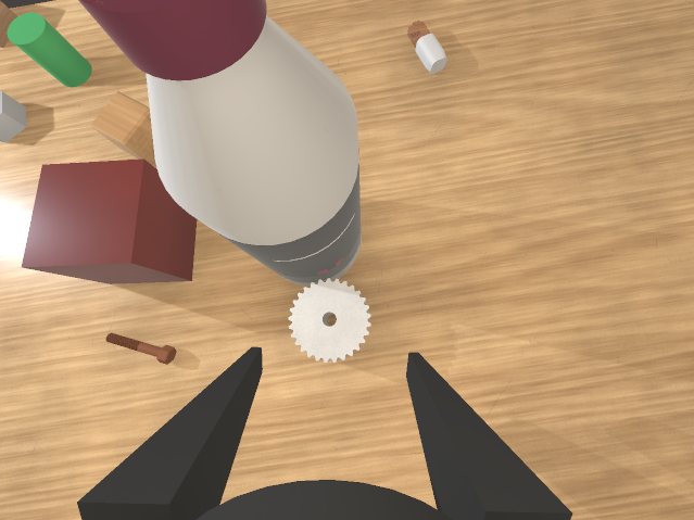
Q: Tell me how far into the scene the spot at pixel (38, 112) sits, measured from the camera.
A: 24.5 cm
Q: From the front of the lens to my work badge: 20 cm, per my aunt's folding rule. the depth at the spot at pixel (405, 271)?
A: 20.2 cm
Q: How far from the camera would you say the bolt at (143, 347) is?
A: 19.3 cm
